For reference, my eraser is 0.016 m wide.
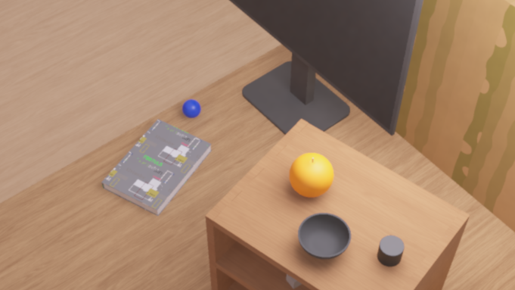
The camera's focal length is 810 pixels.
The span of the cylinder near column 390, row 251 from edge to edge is 0.04 m.
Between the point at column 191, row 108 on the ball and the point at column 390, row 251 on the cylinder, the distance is 0.72 m.
